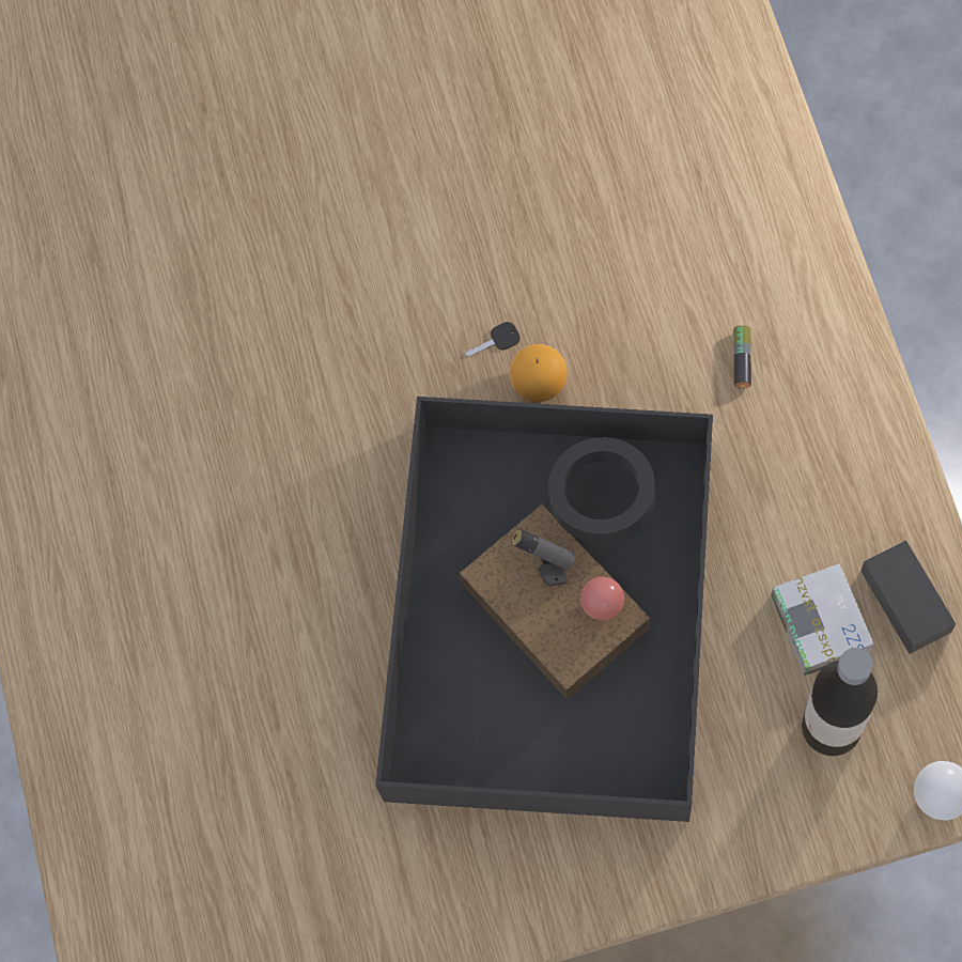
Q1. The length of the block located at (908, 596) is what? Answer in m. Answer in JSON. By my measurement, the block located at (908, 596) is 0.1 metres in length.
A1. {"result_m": 0.1}

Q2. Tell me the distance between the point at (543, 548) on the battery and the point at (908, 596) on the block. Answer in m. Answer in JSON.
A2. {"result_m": 0.36}

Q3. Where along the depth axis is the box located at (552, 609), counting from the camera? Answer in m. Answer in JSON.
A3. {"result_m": 2.08}

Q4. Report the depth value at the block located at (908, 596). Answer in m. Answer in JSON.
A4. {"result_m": 2.09}

